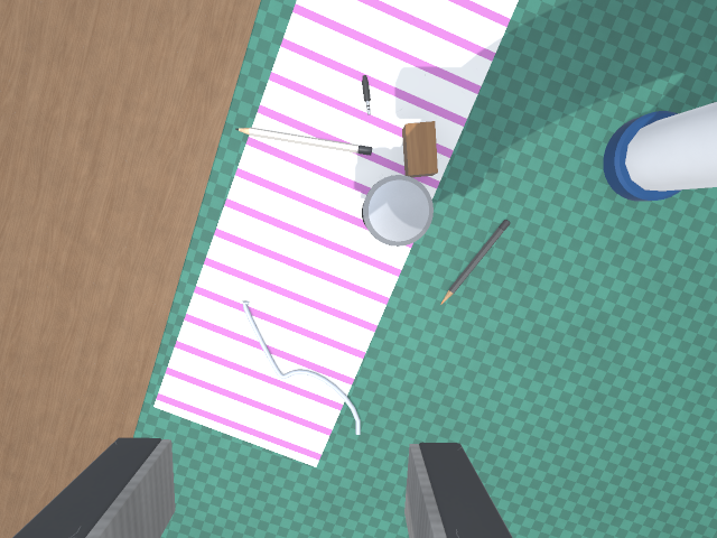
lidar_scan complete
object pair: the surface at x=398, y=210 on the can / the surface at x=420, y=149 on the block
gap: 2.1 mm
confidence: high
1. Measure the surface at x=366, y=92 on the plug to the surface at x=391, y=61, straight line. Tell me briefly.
Straight line: 43 mm.
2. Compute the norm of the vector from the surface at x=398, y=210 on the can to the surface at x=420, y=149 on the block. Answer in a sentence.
Roughly 128 mm. The 2.1 mm figure must have the wrong number or unit.
